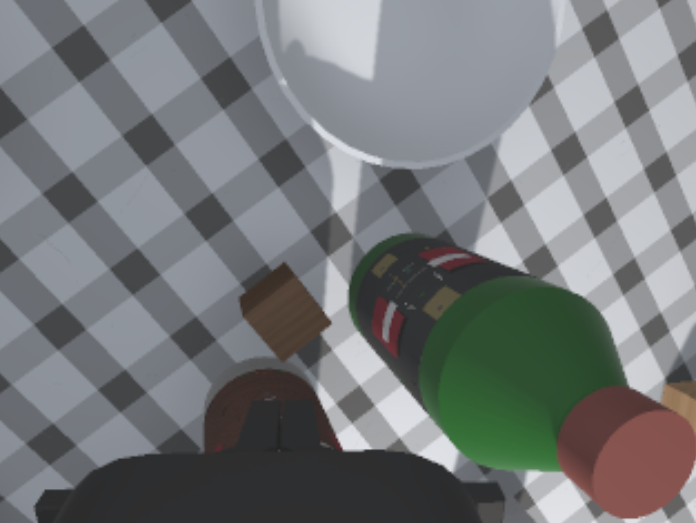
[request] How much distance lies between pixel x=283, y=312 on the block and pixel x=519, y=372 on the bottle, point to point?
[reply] about 4.3 in
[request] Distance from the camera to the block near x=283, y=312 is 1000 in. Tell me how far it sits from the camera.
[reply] I think there's been a mix-up: it looks like 8.8 in, not 1000 in.
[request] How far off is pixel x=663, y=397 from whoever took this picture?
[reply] about 13.2 in
